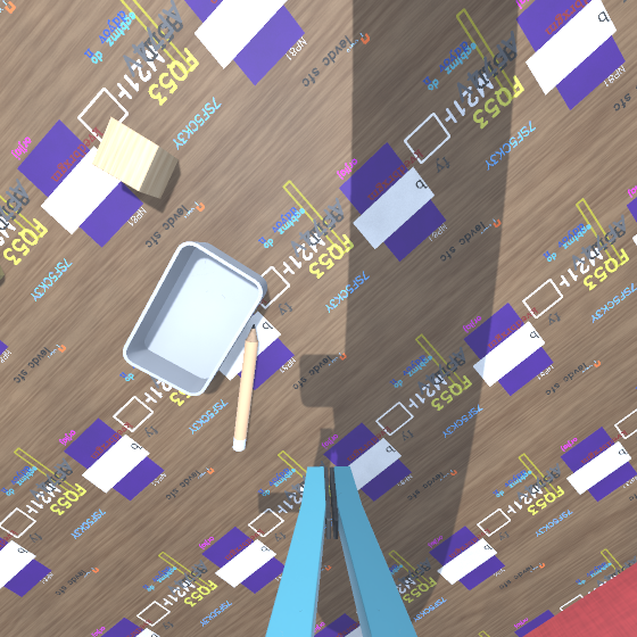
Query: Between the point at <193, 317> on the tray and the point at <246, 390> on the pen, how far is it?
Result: About 0.069 meters.
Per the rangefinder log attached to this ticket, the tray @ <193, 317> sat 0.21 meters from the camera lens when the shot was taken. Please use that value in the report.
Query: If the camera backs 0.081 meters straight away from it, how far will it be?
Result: That comes to 0.291 meters.
